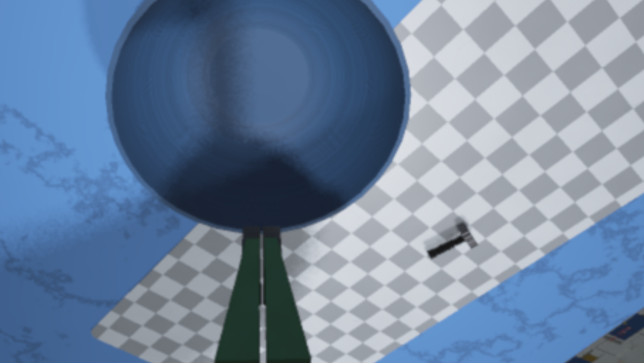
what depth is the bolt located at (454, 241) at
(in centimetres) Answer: 36.6
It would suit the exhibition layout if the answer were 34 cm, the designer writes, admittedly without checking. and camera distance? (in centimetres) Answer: 36.6
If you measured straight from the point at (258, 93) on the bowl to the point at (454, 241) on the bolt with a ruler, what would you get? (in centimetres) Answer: 19.9
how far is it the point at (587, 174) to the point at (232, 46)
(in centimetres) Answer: 28.2
